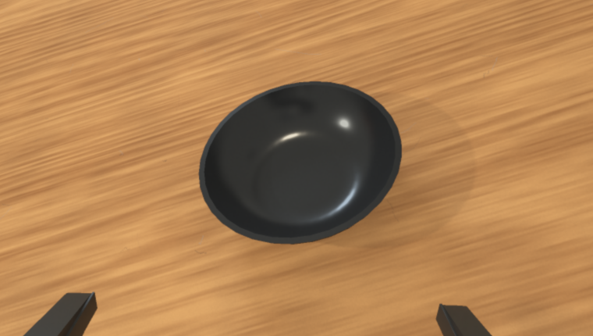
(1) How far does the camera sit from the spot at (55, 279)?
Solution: About 225 mm
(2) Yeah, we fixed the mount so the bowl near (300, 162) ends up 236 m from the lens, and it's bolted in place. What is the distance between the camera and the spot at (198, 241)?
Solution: About 222 mm
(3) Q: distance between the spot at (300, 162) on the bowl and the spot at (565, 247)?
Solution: About 130 mm
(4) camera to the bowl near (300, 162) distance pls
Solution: 236 m can't be right. It looks like about 236 mm.
